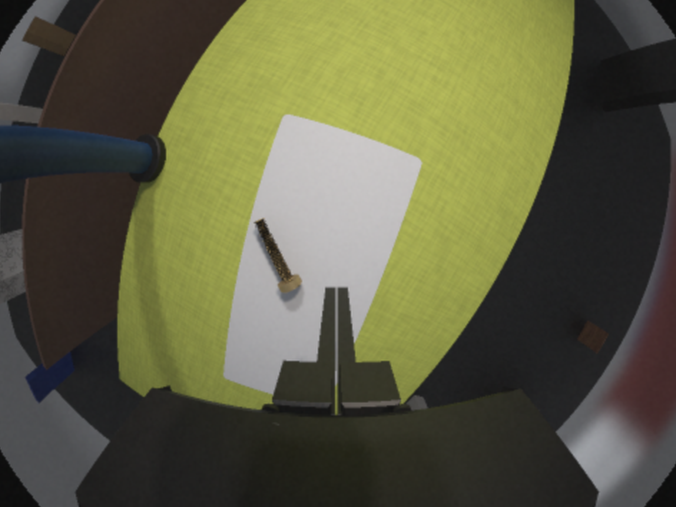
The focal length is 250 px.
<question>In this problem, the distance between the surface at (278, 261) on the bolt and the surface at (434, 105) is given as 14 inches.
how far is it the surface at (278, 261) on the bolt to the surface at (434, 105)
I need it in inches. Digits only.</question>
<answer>14</answer>
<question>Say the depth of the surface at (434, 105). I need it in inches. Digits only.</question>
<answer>13.1</answer>
